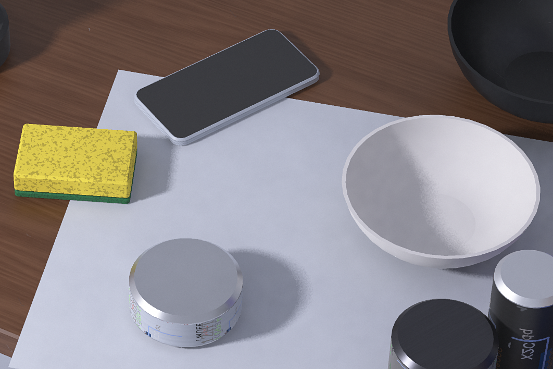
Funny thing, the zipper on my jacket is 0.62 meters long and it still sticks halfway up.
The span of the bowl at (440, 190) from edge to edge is 0.15 meters.
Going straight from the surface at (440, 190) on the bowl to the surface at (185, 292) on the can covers 0.24 meters.
